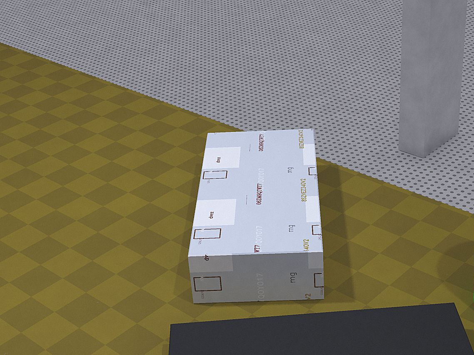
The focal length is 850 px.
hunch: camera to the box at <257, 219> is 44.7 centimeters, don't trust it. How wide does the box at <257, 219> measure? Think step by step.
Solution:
Depth ≈ 57.5 cm
Endpoints: (194, 218), (319, 213)
Apparent size = √((319 − 194)² + (218 − 213)²) = 125 px
True size = depth × apparent size ÷ focal length = 57.5 × 125 ÷ 850 = 8.5 cm
